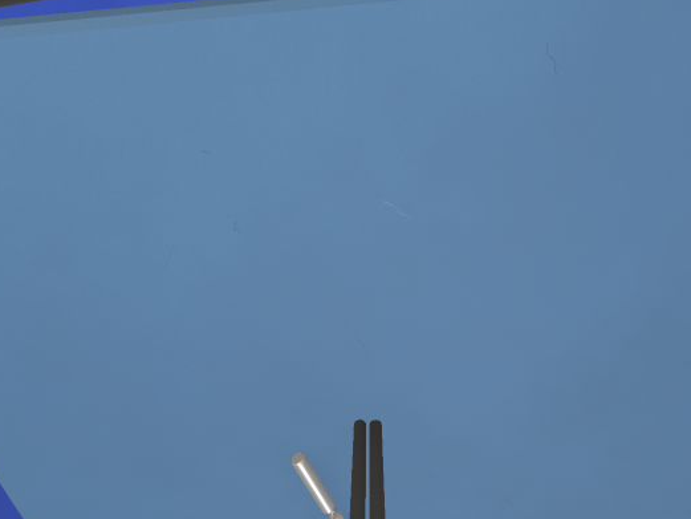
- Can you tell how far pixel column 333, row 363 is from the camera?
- 147 mm.
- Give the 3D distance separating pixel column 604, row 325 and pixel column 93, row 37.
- 148 mm.
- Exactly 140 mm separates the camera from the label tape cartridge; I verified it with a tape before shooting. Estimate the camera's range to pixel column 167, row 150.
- 113 mm.
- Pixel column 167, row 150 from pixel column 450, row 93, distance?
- 62 mm.
